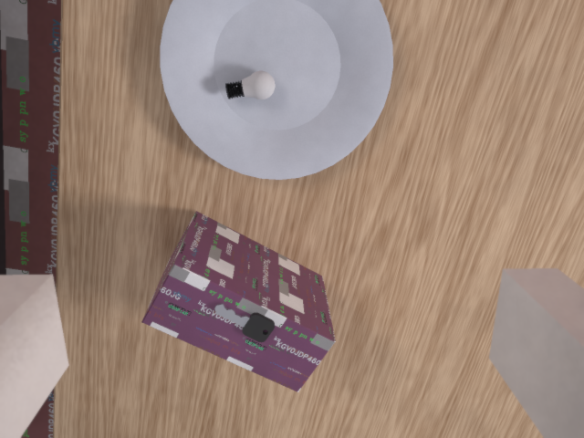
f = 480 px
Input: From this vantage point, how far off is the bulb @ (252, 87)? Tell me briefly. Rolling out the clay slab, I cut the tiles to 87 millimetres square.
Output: Close to 340 millimetres.
